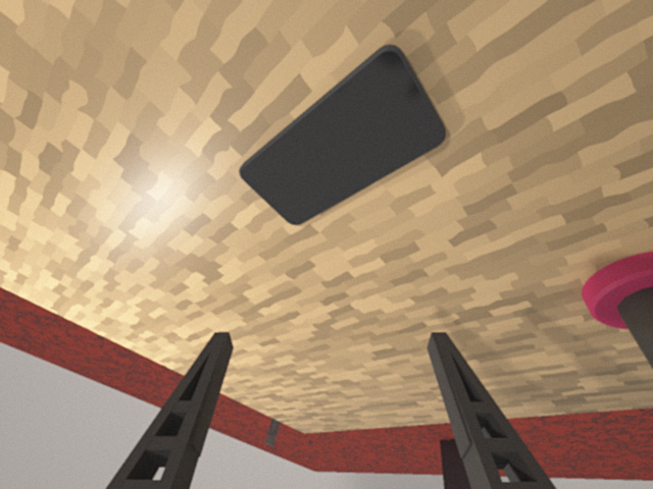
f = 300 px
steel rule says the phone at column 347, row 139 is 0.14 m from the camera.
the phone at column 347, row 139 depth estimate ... 0.14 m
